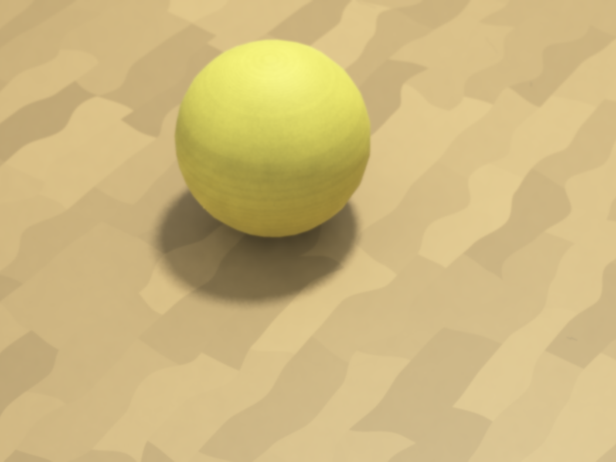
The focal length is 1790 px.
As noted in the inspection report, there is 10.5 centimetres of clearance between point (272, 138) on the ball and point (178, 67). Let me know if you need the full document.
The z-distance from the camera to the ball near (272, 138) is 46.2 centimetres.
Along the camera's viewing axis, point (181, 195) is 51.2 centimetres out.
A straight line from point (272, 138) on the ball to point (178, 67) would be 10.5 centimetres long.
